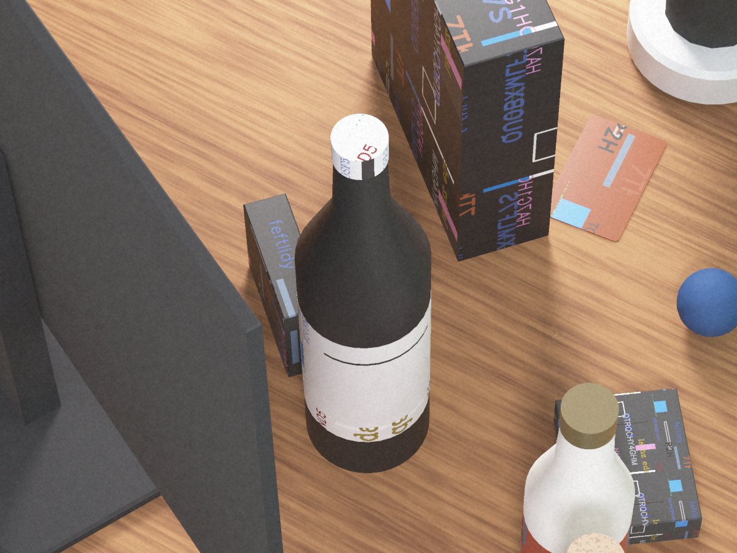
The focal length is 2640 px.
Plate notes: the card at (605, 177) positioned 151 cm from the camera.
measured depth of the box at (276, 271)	141 cm
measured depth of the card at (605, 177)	151 cm
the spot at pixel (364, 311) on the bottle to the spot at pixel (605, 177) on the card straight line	28 cm
